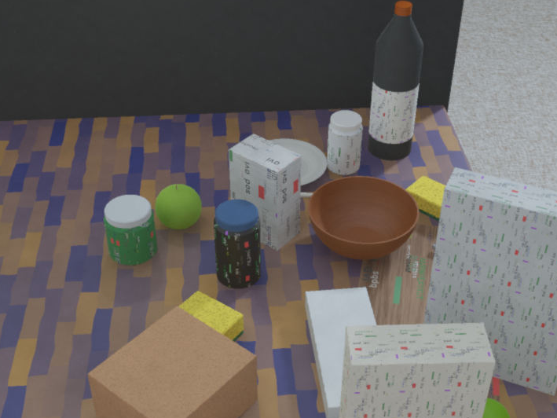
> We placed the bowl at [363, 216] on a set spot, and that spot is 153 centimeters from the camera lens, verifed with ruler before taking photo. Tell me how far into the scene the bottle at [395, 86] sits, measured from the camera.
159 centimeters.
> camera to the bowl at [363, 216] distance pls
153 centimeters.
